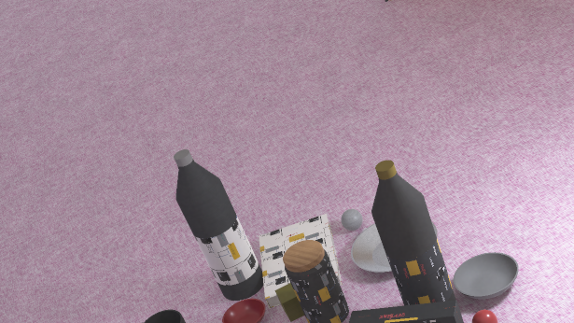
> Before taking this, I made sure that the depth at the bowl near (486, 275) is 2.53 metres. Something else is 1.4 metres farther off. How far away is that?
3.93 metres
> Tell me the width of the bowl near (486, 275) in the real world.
0.15 metres
